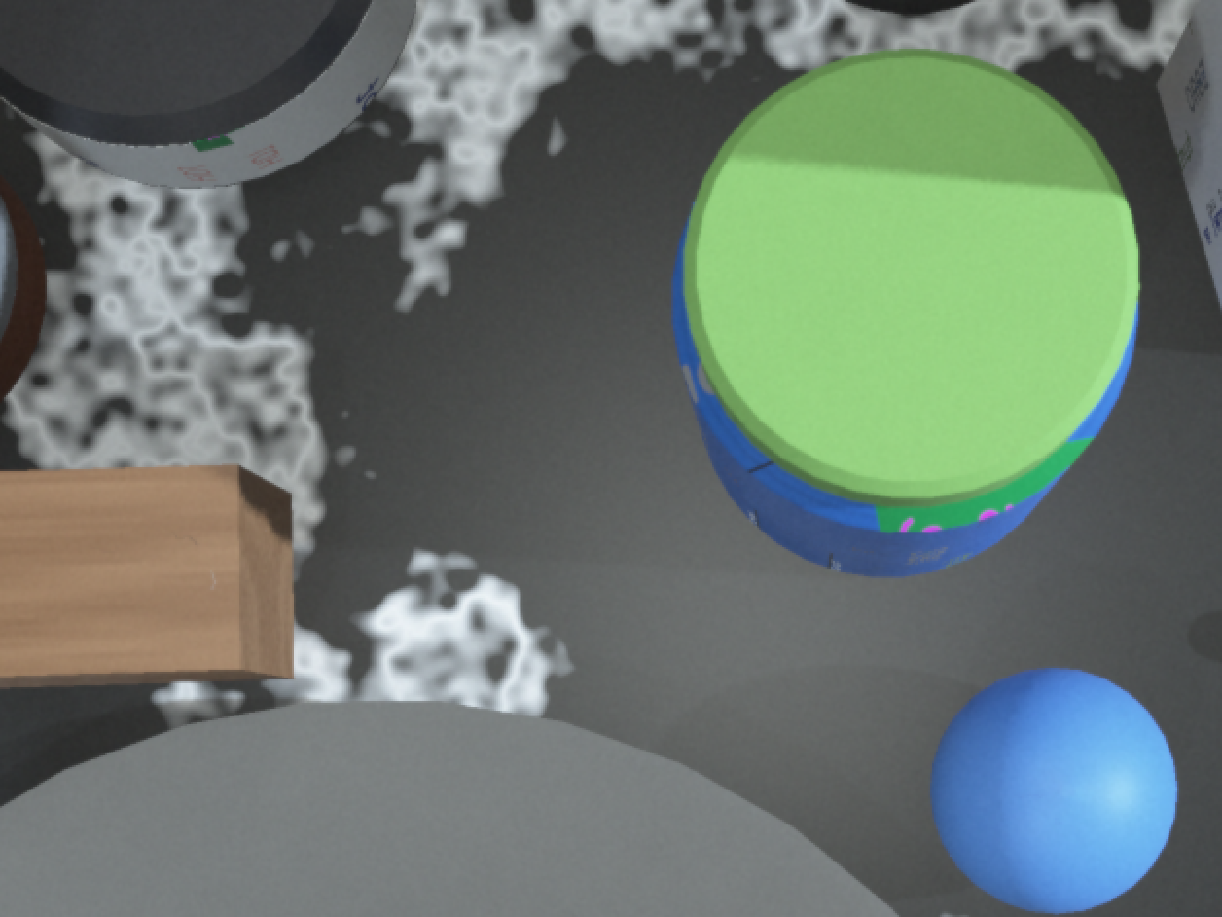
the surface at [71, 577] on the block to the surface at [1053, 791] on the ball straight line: 16.9 cm
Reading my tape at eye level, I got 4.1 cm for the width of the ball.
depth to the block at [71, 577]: 34.4 cm
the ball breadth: 4.1 cm
